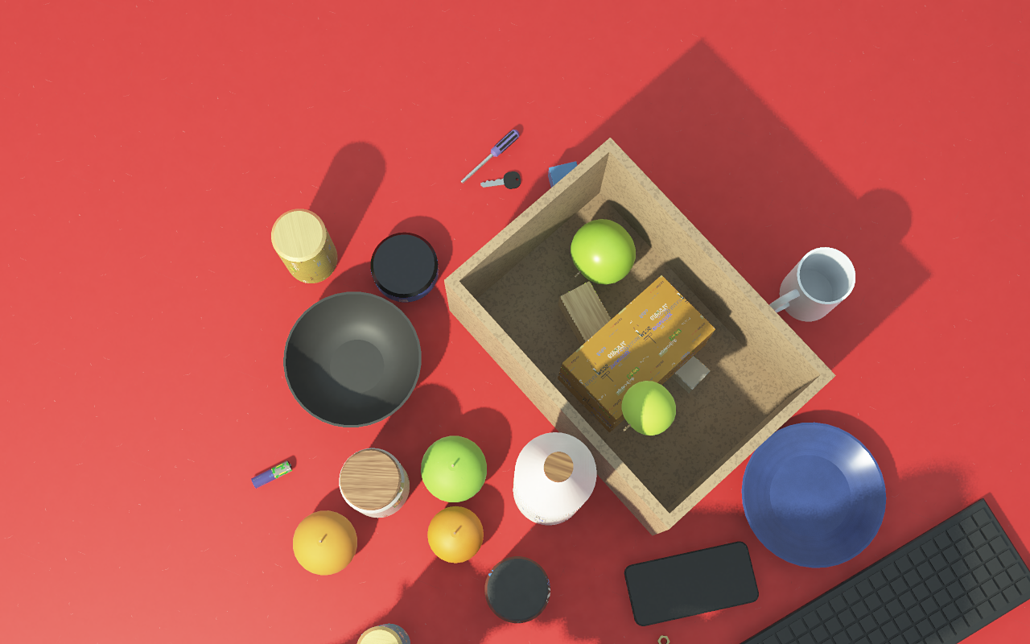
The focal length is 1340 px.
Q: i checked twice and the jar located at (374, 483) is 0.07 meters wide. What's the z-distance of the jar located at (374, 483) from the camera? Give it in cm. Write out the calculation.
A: Physical size = 7.0 cm (as stated)
Endpoints: (349, 458), (399, 508)
Apparent size = sqrt((399 - 349)^2 + (508 - 458)^2) = 71 px
Depth = focal length * physical size / apparent size = 1340 * 7.0 / 71 = 132.1 cm
